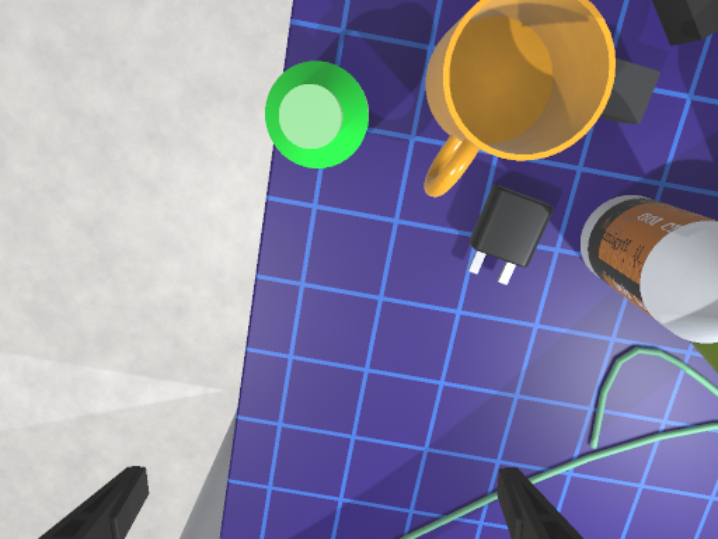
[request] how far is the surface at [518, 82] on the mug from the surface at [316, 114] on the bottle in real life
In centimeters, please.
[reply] roughly 16.3 cm
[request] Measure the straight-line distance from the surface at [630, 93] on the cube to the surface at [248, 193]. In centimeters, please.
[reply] roughly 87.7 cm
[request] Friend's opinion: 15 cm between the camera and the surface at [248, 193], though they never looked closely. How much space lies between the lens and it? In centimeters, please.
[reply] roughly 114 cm
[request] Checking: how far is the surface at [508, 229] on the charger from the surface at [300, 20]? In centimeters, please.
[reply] roughly 18.9 cm
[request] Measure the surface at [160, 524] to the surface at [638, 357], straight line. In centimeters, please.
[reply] roughly 125 cm
